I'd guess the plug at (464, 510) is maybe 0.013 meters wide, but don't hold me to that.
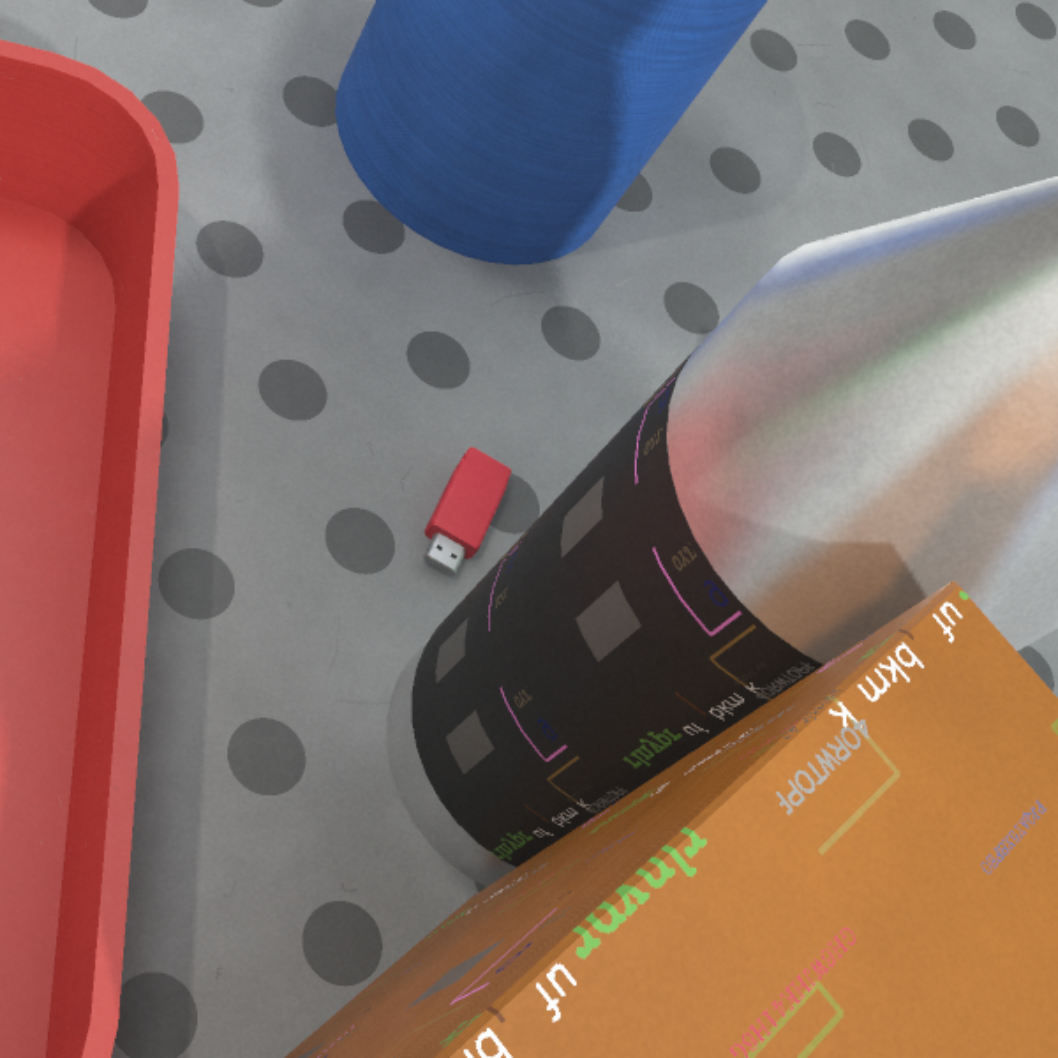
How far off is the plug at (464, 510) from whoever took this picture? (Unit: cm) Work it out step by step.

Physical size ≈ 1.3 cm
Opposite edges: (439, 500), (490, 524)
Apparent size = √((490 − 439)² + (524 − 500)²) = 56 px
Focal length ≈ 1580 px
Distance = focal length × physical size ÷ apparent size = 1580 × 1.3 ÷ 56 = 36.7 cm
